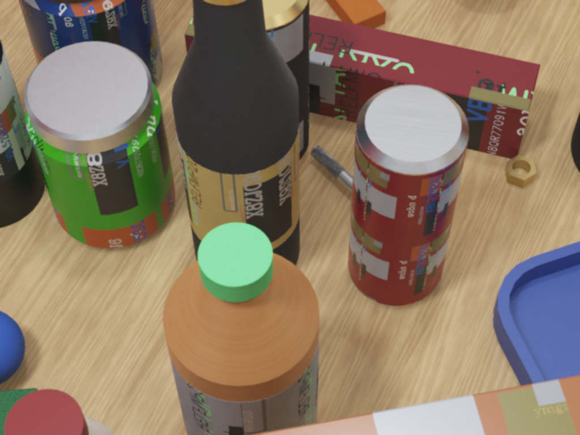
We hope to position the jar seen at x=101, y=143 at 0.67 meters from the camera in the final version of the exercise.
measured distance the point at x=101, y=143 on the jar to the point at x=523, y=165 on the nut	0.256 meters.
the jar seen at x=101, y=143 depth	0.58 meters.
